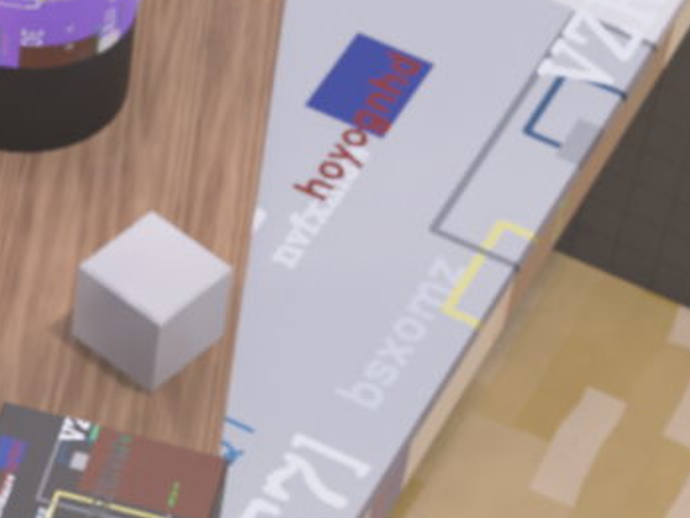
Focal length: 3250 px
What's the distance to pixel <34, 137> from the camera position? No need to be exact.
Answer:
108 cm
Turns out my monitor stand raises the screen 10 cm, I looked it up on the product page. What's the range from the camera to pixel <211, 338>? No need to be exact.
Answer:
103 cm
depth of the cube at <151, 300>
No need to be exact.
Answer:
100 cm
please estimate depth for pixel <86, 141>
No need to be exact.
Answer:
109 cm
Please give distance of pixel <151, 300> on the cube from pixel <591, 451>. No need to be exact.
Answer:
94 cm
